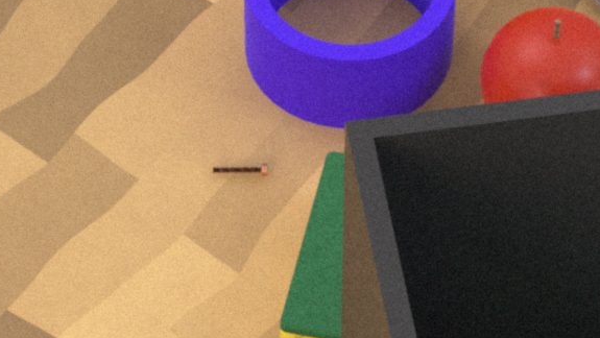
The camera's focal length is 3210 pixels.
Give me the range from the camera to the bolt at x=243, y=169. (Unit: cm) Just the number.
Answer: 140
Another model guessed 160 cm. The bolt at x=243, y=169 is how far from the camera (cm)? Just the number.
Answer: 140
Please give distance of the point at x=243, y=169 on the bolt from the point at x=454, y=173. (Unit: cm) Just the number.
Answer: 24.9
